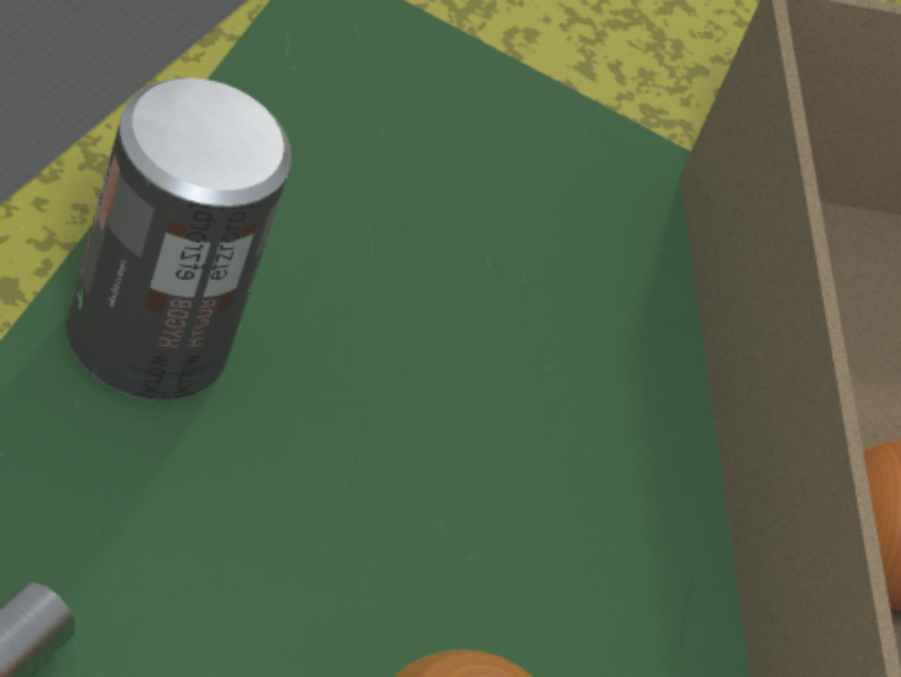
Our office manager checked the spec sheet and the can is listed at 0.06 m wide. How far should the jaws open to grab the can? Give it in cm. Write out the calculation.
Physical span ≈ 6.0 cm (given)
No estimate is needed, so the answer is 6.0 cm.
